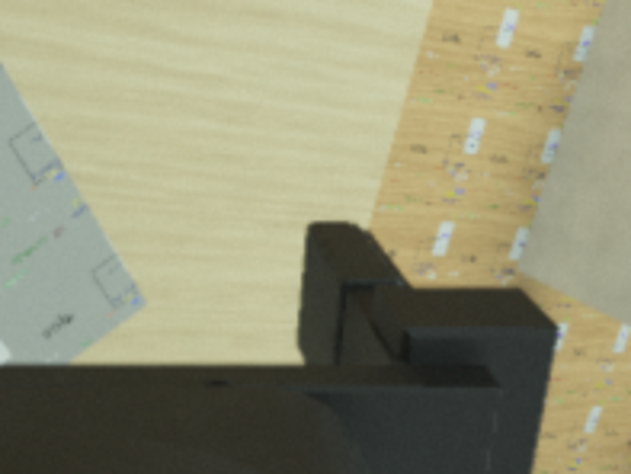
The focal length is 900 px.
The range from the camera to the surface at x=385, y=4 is 37.9 centimetres.
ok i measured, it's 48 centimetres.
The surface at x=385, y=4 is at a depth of 48 centimetres.
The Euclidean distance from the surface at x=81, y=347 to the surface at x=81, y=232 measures 6 centimetres.
